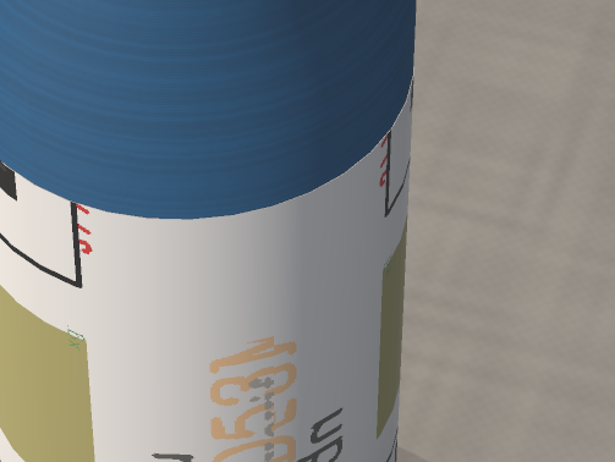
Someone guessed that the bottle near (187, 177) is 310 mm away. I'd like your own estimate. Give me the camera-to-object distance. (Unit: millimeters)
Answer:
approx. 348 mm
